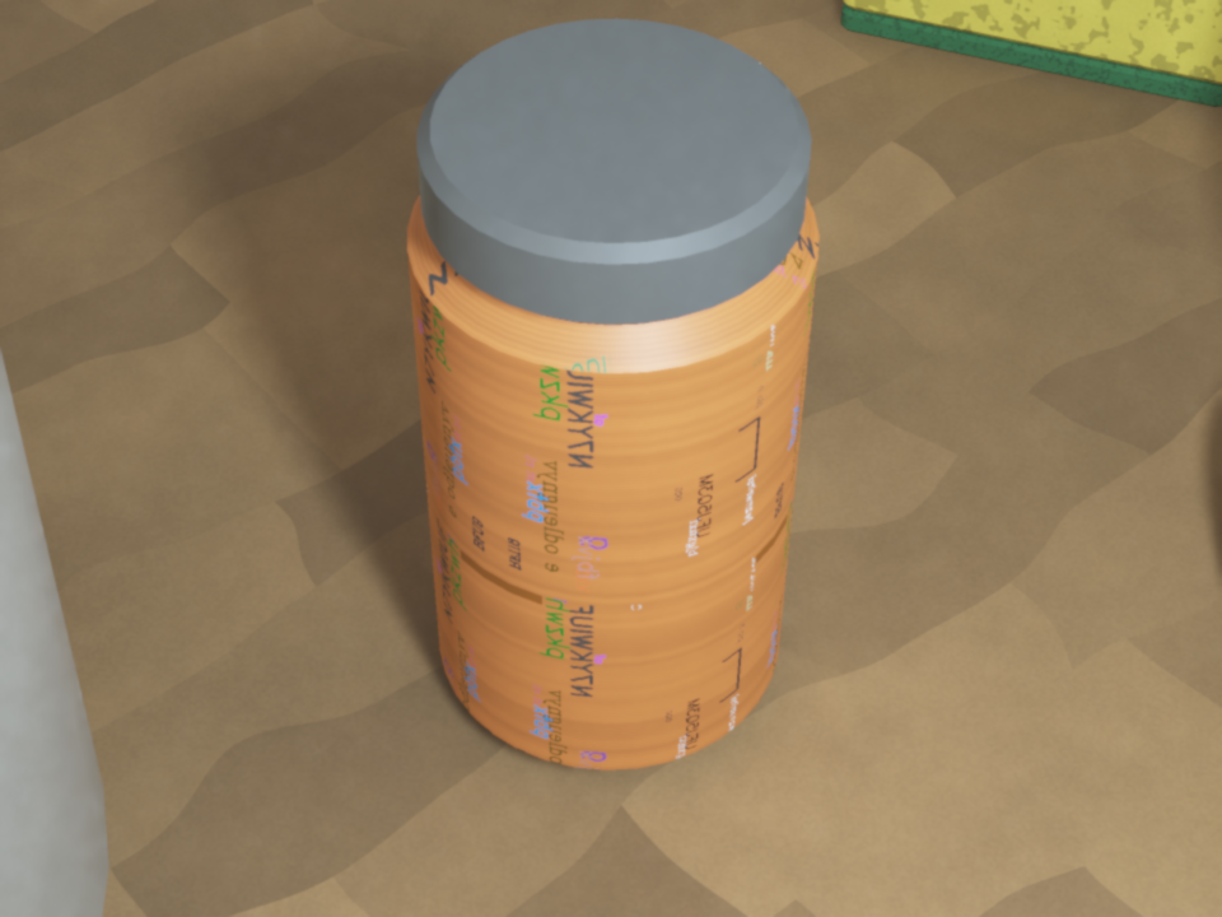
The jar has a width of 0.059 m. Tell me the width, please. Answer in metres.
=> 0.059 m
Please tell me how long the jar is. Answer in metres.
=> Approx. 0.126 m
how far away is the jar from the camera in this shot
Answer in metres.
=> Approx. 0.298 m
